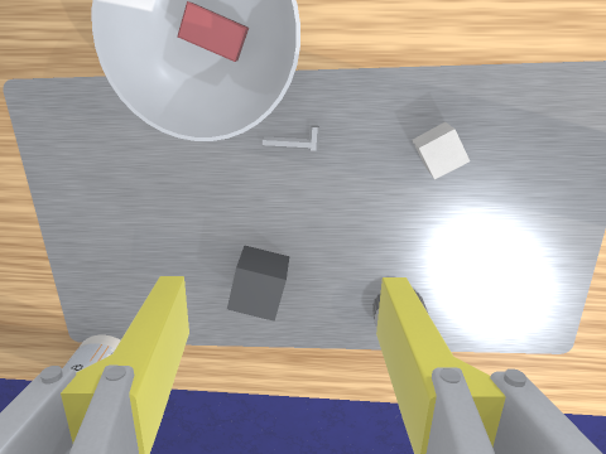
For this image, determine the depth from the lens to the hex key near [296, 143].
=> About 15.1 inches
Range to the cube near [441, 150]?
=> About 14.1 inches
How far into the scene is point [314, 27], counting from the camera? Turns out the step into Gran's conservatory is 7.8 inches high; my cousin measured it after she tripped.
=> About 13.9 inches
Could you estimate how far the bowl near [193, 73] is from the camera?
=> About 14.4 inches
